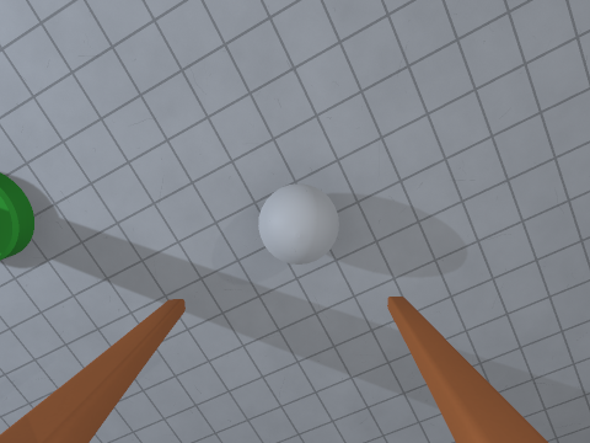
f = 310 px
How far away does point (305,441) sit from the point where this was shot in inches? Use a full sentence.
In camera coordinates, point (305,441) has a depth of 13.9 in.

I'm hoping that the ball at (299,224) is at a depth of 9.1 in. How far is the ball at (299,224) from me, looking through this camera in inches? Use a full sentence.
The camera is separated from the ball at (299,224) by 8.9 in.

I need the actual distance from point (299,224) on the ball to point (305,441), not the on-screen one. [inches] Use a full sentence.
The segment joining point (299,224) on the ball and point (305,441) has a length of 11 in.

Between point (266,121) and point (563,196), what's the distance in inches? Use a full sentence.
From point (266,121) to point (563,196) it is 10.9 in.

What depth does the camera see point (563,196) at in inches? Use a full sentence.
The range from the camera to point (563,196) is 11 in.

